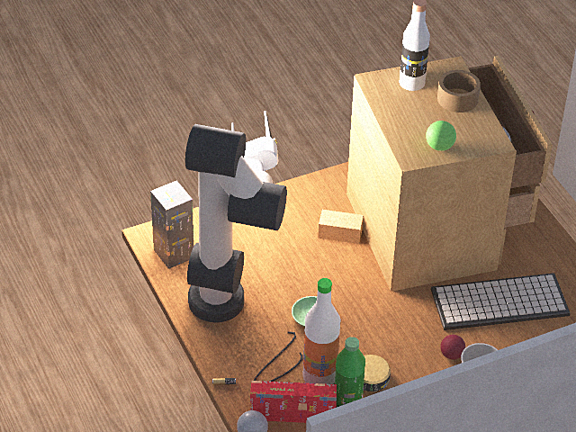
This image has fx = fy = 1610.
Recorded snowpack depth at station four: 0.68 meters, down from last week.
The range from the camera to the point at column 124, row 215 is 5.2 meters.
